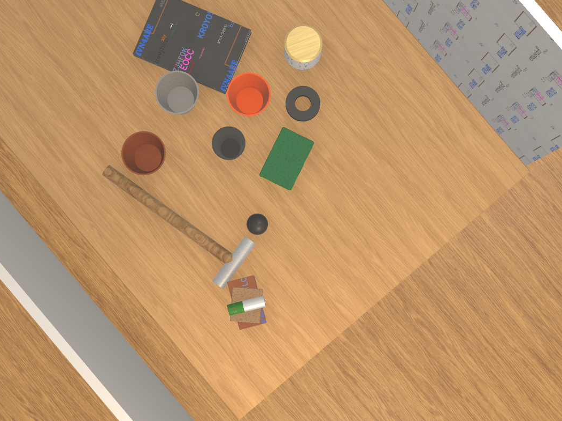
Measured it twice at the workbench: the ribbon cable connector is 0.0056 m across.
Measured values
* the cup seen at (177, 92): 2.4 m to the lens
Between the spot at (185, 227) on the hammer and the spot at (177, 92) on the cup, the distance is 0.2 m.
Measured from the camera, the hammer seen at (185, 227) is 2.4 m away.
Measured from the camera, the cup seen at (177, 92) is 2.4 m away.
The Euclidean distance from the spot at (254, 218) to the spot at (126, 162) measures 0.2 m.
